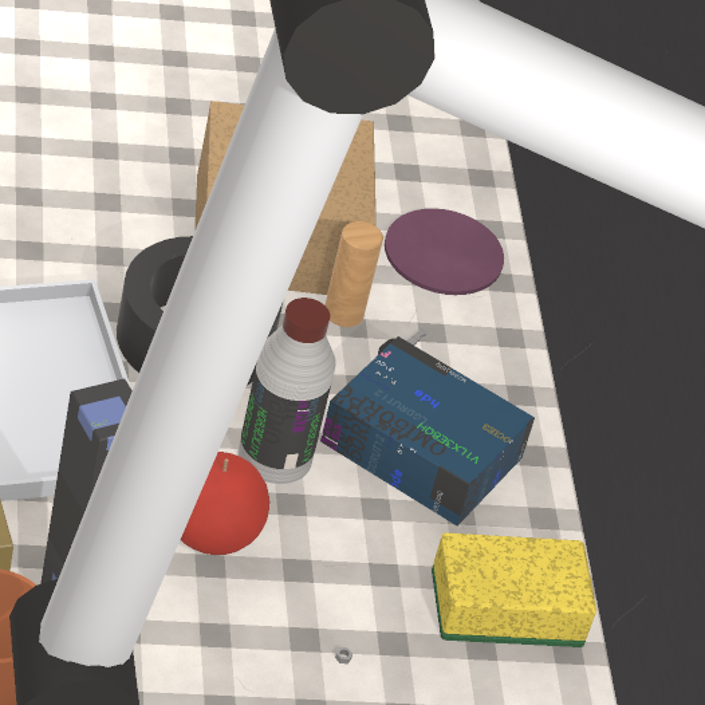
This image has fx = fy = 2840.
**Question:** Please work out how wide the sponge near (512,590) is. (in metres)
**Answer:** 0.07

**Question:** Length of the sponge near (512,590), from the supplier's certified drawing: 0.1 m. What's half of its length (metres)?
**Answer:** 0.05

